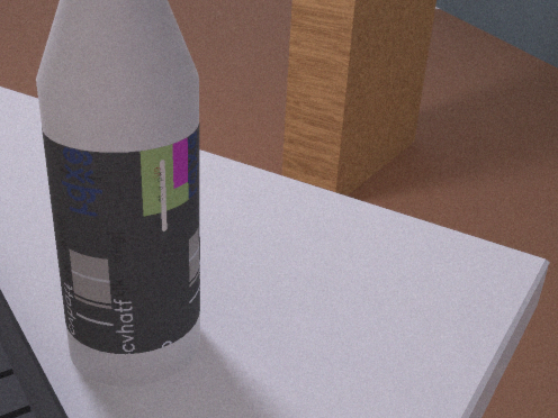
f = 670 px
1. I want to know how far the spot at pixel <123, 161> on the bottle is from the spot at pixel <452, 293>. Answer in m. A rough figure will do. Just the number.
0.17
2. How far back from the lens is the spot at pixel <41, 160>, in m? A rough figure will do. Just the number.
0.4
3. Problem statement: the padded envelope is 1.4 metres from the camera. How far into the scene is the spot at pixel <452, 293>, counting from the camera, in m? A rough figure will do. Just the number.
0.3
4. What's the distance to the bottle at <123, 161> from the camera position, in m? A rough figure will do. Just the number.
0.2
